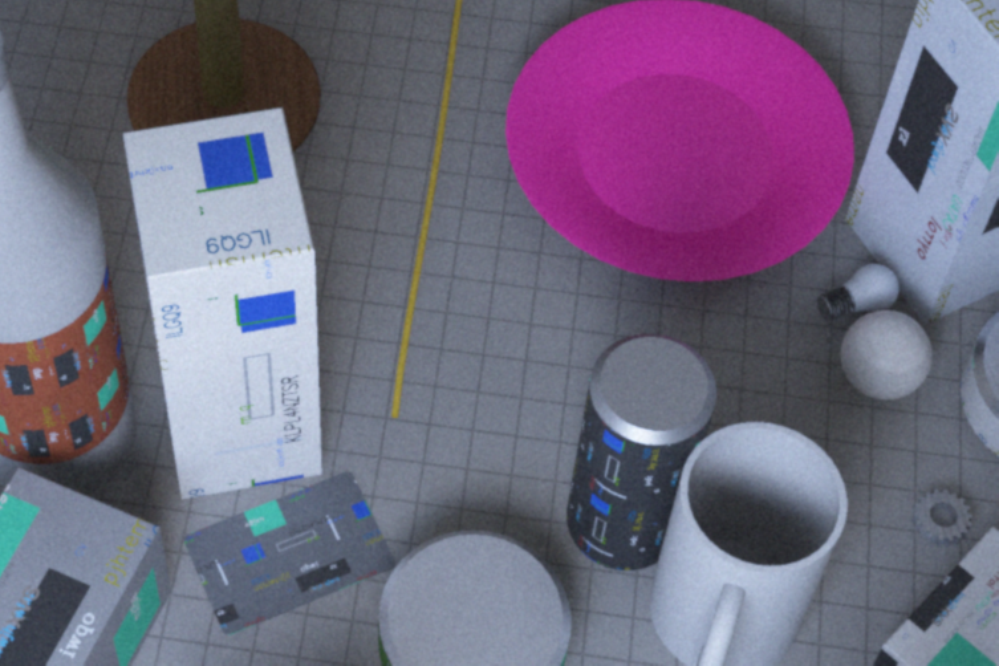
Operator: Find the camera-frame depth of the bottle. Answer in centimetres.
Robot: 86.2 cm
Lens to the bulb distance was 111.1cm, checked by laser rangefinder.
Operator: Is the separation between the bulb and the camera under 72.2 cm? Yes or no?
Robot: No
